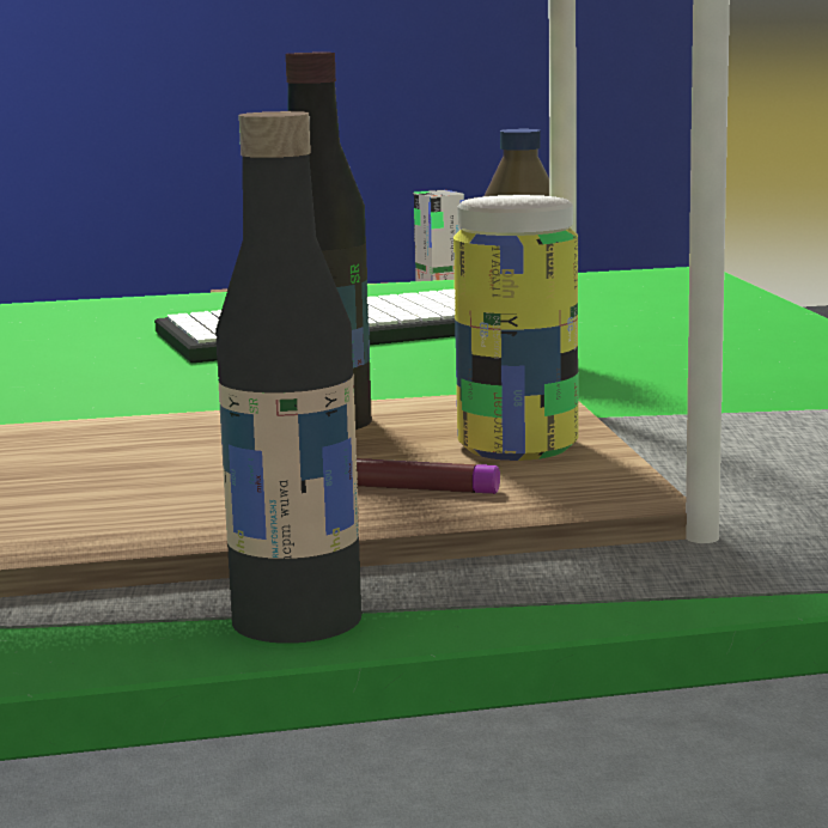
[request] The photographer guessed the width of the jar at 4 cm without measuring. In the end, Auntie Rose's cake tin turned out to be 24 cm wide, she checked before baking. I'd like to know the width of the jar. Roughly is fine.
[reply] 7 cm.
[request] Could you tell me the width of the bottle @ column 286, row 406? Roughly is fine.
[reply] 6 cm.
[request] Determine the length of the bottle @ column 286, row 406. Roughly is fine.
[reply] 23 cm.
